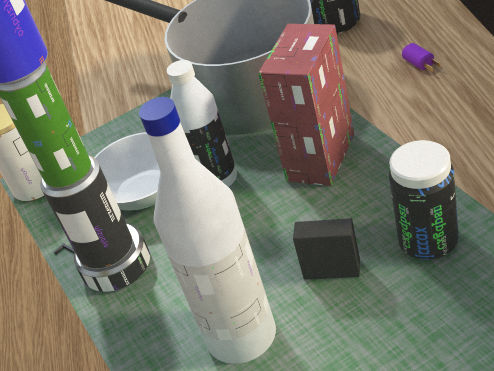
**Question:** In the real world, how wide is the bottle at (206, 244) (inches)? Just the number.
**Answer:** 2.9

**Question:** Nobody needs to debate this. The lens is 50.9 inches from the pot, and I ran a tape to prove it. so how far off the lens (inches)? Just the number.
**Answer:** 50.9

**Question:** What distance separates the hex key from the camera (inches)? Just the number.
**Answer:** 42.7

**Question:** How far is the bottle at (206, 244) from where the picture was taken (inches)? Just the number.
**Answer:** 30.2

